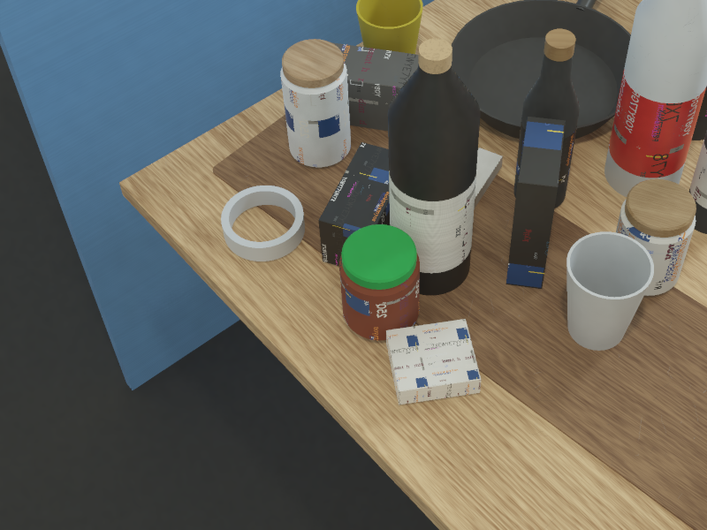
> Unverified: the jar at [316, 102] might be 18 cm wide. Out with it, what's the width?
7.2 cm
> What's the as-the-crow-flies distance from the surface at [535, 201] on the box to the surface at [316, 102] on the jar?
28.9 cm
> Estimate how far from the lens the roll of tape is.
130.2 cm
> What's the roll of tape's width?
9.2 cm
